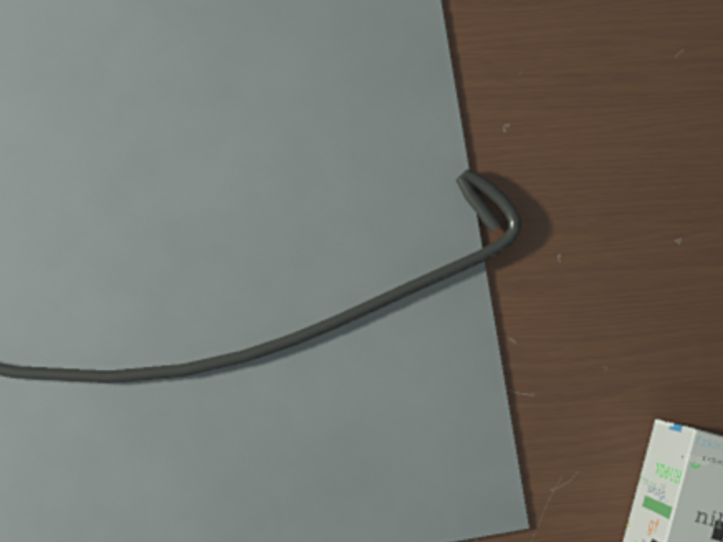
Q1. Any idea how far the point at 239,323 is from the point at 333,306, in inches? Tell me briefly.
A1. The Euclidean distance from the point at 239,323 to the point at 333,306 measures 1.7 in.

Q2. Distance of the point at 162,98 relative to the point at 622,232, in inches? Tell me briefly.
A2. The distance from the point at 622,232 to the point at 162,98 is 8.8 in.

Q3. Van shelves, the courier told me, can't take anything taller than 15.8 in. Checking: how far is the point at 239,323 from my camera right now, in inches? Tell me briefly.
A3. Measured from the camera, the point at 239,323 is 17.1 in away.

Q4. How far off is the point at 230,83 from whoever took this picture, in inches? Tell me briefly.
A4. The point at 230,83 has a depth from the camera of 17.4 in.

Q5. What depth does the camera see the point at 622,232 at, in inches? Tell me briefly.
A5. The point at 622,232 has a depth from the camera of 18.1 in.

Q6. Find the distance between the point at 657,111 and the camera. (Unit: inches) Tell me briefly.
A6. The distance from the camera to the point at 657,111 is 18.3 in.

